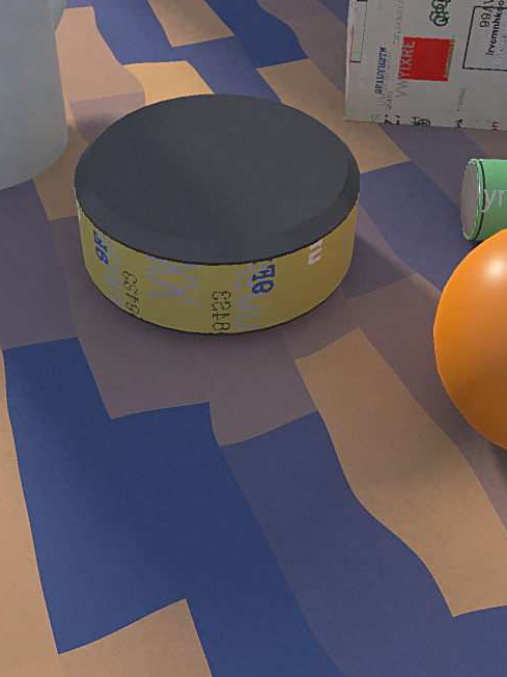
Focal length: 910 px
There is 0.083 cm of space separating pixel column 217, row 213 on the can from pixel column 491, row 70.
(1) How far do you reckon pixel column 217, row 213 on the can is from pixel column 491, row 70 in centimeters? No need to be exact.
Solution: I think there's been a mix-up: it looks like 14 cm, not 0.083 cm.
